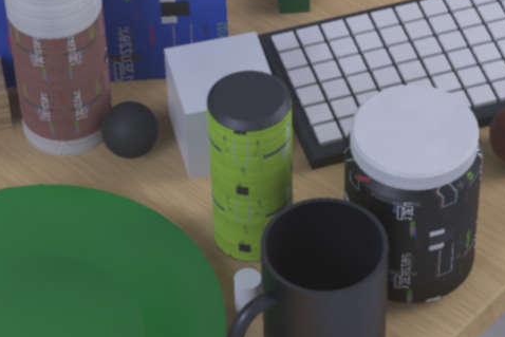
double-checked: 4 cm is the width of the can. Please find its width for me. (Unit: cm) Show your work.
Actual span = 4.0 cm, as given
So the width is 4.0 cm.
